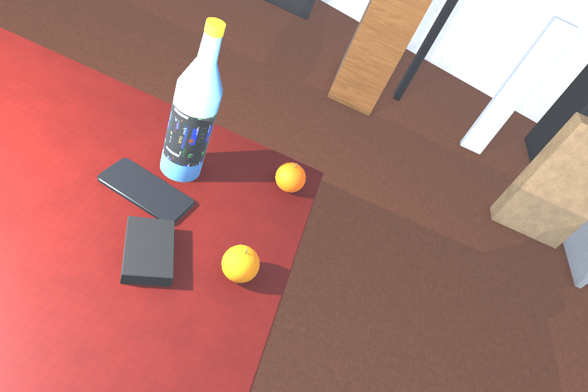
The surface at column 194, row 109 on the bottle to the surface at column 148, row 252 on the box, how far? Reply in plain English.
Going straight from the surface at column 194, row 109 on the bottle to the surface at column 148, row 252 on the box covers 237 millimeters.
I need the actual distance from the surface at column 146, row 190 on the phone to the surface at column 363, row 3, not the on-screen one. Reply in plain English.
The distance from the surface at column 146, row 190 on the phone to the surface at column 363, row 3 is 3325 millimeters.
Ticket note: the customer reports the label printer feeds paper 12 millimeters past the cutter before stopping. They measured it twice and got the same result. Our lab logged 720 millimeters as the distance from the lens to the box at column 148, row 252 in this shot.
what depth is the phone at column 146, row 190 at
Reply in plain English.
Relative to the camera, the phone at column 146, row 190 sits at a depth of 823 millimeters.
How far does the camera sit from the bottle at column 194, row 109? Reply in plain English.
The depth at the bottle at column 194, row 109 is 767 millimeters.
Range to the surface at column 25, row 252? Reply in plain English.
The range from the camera to the surface at column 25, row 252 is 678 millimeters.
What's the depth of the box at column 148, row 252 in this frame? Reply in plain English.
The camera sees the box at column 148, row 252 at a depth of 720 millimeters.
